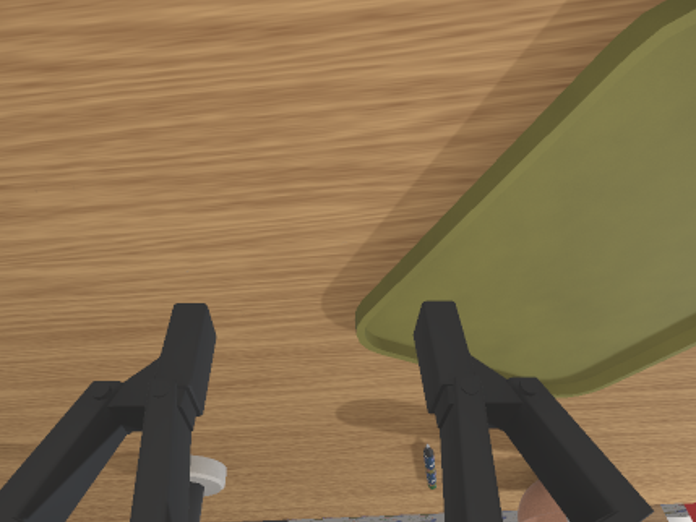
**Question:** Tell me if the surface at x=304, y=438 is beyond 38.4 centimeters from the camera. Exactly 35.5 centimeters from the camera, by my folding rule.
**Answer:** No

